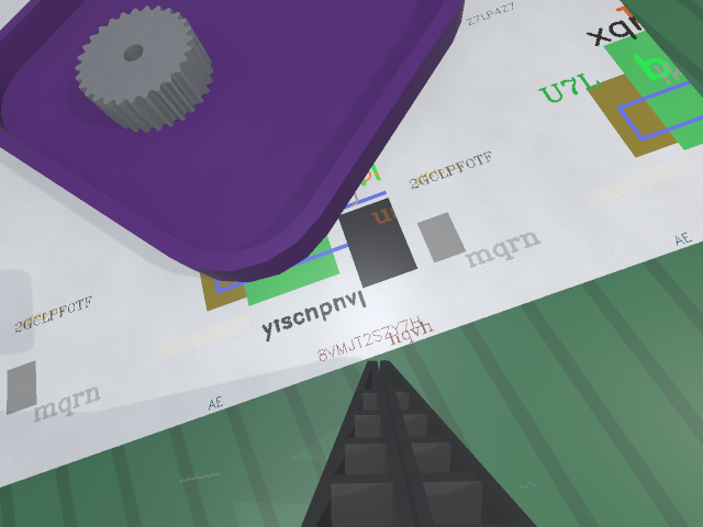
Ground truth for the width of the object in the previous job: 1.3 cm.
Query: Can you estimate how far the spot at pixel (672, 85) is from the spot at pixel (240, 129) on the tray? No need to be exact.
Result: 18 cm
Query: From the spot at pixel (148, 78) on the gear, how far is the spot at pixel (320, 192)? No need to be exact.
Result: 9 cm
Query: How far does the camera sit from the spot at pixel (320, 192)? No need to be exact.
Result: 13 cm
